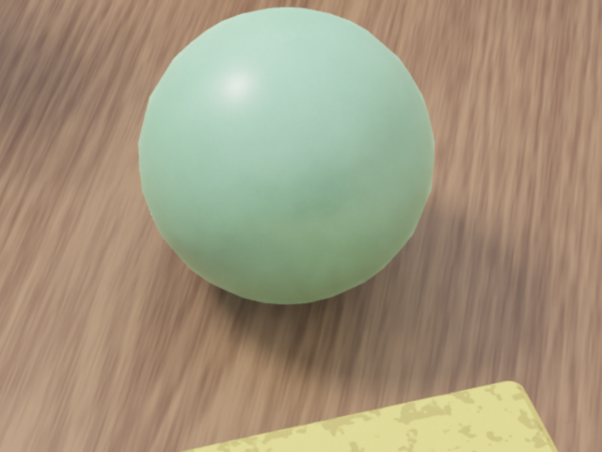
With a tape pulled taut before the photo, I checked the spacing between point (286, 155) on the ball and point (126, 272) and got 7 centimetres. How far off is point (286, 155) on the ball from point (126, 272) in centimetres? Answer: 7 centimetres
